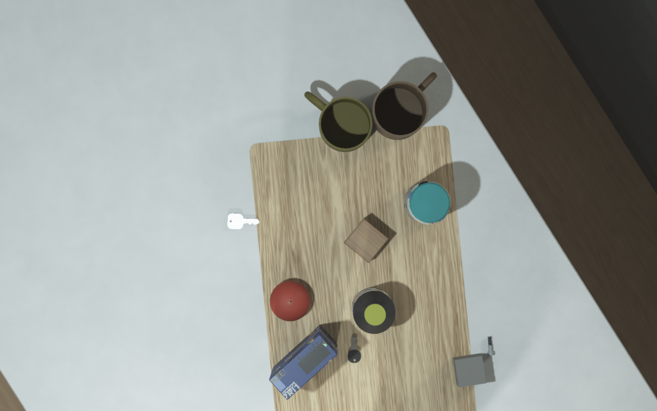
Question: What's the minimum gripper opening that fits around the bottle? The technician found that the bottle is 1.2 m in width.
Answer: 1.2 m can't be right. It looks like about 0.06 m.

